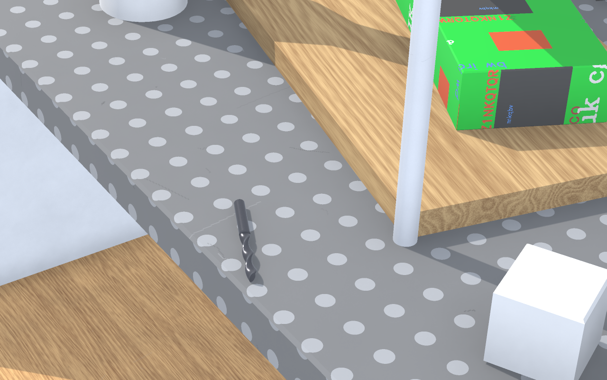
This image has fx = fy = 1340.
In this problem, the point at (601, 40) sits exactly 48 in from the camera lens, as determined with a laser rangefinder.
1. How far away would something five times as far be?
It works out to 240 in.
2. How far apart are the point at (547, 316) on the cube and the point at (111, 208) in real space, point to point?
I get 66.8 in.
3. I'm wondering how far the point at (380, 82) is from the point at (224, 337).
I get 49 in.
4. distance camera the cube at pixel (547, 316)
That's 31.8 in.
